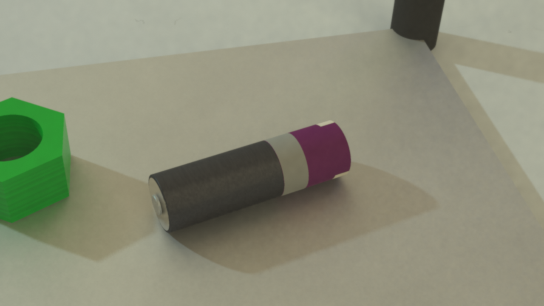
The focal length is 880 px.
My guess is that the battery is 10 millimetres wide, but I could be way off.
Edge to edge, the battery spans 20 millimetres.
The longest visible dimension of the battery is 72 millimetres.
